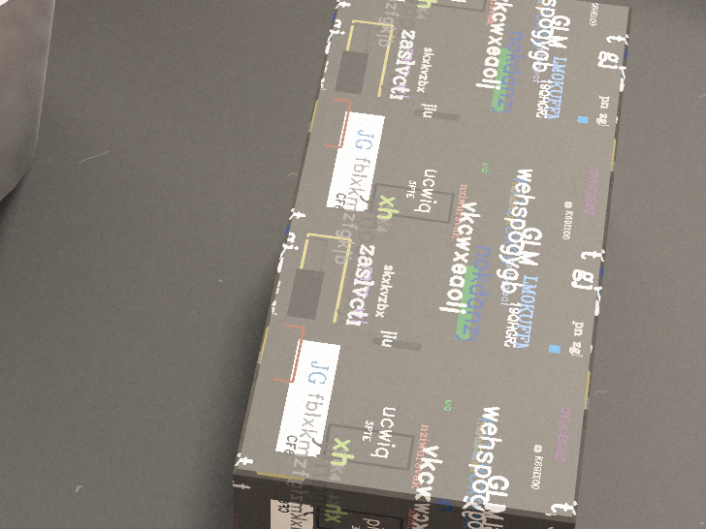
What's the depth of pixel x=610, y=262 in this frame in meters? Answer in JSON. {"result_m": 0.534}
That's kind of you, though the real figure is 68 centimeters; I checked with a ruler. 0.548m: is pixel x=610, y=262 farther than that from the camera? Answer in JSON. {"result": true}
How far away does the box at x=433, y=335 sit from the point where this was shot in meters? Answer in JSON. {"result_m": 0.556}
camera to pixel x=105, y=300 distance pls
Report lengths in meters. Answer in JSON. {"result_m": 0.667}
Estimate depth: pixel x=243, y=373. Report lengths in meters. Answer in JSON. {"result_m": 0.652}
